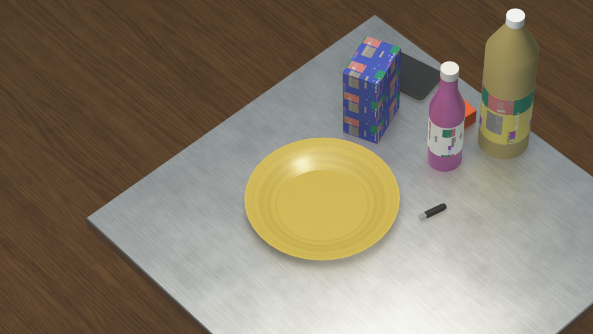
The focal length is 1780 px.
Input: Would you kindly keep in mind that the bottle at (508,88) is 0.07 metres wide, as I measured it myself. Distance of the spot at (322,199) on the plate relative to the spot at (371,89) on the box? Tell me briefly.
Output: 0.16 metres
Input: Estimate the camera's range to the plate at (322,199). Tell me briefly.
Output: 2.44 metres from the camera.
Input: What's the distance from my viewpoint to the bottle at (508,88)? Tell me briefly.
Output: The depth is 2.37 metres.
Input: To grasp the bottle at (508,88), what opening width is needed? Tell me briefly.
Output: It's 0.07 metres, as stated.
